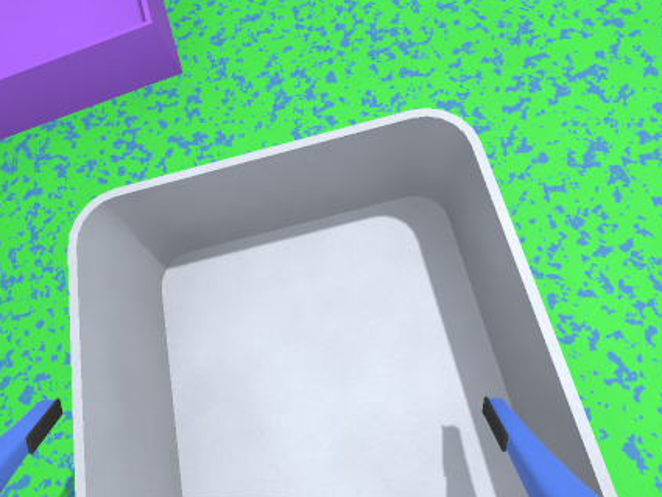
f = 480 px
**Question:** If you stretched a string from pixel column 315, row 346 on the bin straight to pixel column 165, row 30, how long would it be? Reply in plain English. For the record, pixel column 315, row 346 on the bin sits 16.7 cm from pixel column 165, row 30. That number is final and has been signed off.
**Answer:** According to the information above, 16.7 cm.

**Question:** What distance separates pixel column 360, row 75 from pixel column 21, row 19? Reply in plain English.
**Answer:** 19 cm

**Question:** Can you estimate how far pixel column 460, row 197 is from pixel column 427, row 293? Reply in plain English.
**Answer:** 4 cm

